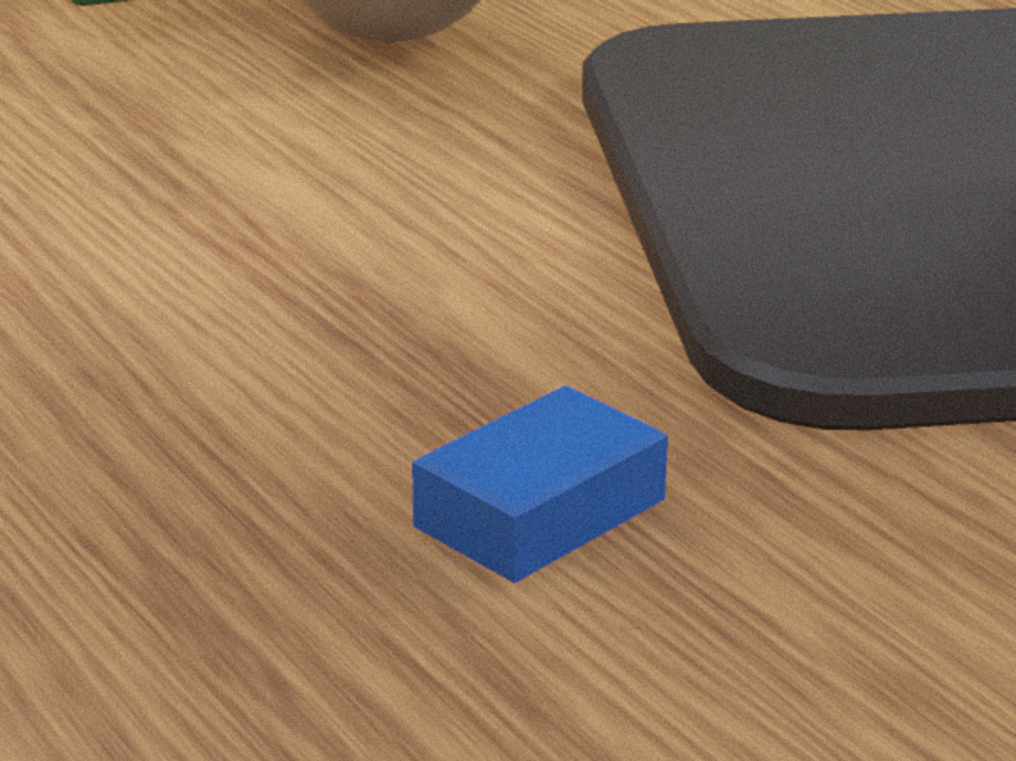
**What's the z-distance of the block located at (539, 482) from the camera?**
35.2cm.

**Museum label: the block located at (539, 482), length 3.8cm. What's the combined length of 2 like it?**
7.6cm.

